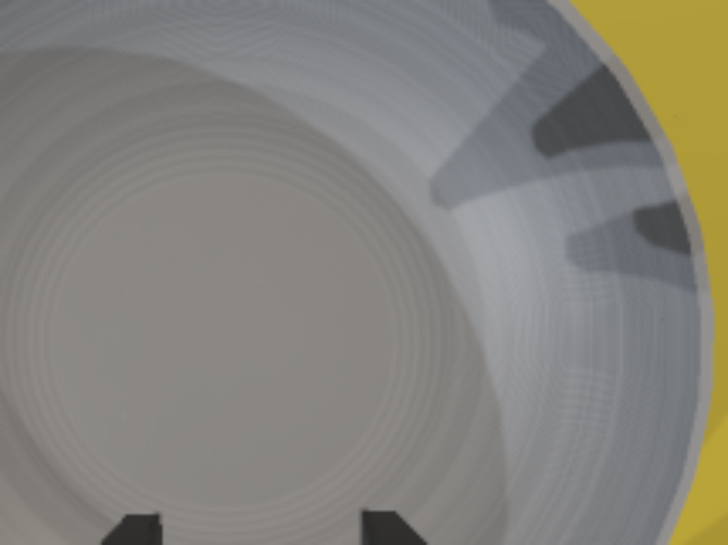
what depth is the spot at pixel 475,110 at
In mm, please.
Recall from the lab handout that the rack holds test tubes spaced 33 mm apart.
182 mm
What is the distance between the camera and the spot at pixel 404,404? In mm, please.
207 mm
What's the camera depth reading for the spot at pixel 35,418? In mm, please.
195 mm
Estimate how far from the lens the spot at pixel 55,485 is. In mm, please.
198 mm
